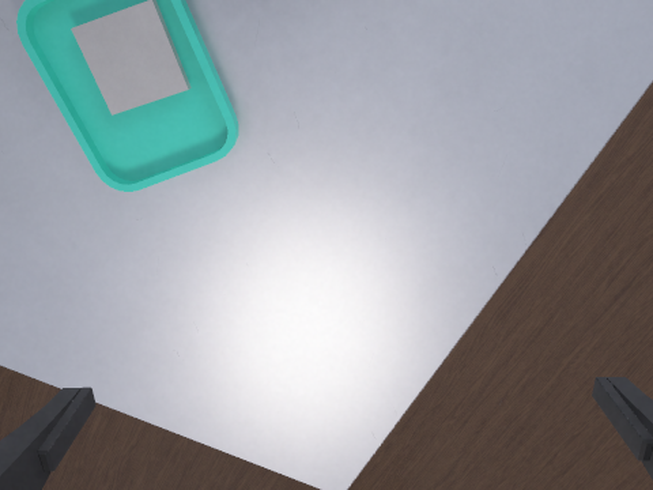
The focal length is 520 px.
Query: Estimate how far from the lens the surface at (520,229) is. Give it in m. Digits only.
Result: 0.359
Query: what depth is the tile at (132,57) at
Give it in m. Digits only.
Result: 0.31
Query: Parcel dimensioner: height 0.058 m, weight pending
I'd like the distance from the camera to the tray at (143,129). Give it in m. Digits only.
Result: 0.334
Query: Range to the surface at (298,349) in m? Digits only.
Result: 0.404
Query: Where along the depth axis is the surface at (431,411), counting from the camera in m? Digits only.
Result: 1.596
